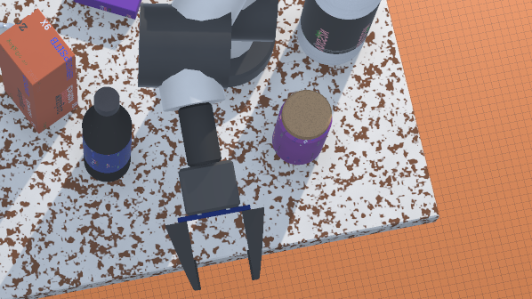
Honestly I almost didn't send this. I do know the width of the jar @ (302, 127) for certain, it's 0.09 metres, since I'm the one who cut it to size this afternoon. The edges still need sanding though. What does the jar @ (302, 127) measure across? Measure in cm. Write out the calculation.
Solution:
Real size = 9.0 cm, as given
So the width is 9.0 cm.
